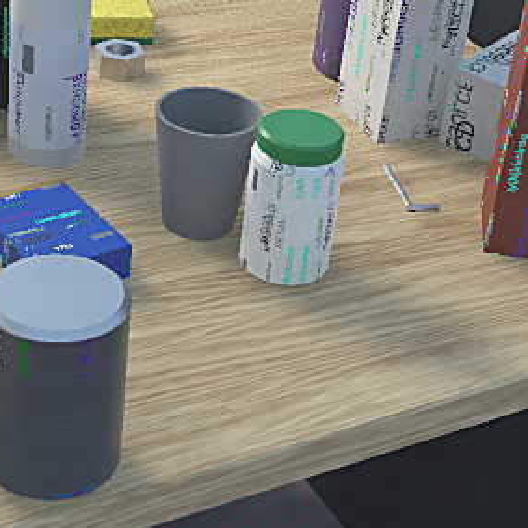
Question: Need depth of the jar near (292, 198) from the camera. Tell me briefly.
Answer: Its depth is about 84.1 centimetres.

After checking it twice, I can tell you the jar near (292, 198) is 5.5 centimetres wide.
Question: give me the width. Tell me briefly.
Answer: 5.5 centimetres

